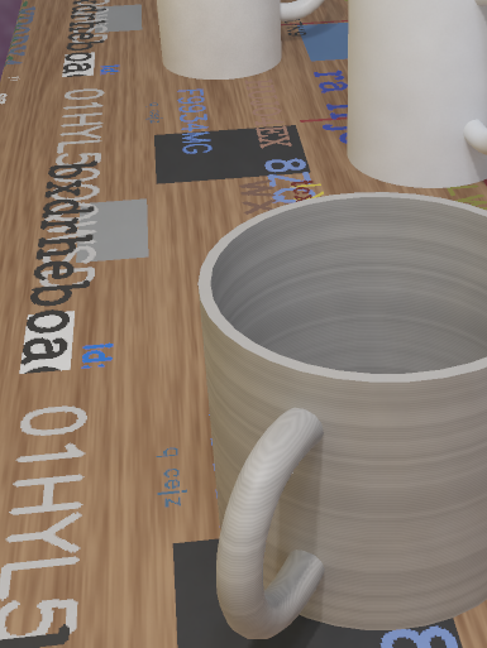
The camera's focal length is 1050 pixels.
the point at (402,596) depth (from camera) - 26 cm
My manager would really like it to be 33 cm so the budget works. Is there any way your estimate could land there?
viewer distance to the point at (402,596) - 26 cm
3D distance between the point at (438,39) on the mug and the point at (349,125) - 7 cm
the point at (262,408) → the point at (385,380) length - 3 cm
